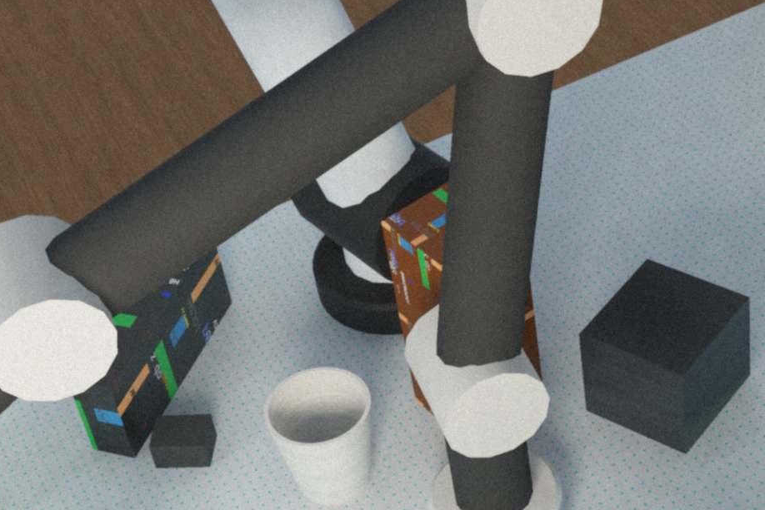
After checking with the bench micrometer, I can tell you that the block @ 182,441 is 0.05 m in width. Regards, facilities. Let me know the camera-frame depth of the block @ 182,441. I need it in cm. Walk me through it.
True span ≈ 5.0 cm (your figure)
Edge pixels: (150, 442), (216, 440)
Span in pixels = √((216 − 150)² + (442 − 440)²) = 66 px
Focal length ≈ 1760 px
Depth = focal length × true span ÷ span in pixels = 1760 × 5.0 ÷ 66 = 133.3 cm
